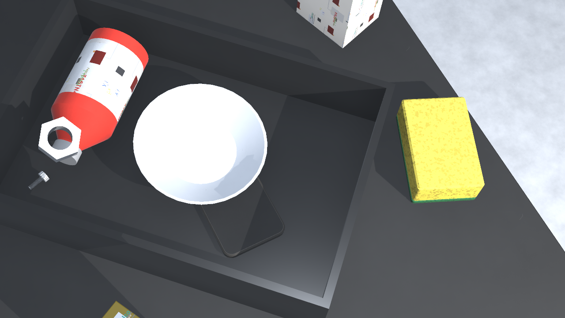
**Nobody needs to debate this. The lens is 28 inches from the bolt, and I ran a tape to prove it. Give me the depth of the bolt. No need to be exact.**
28 inches

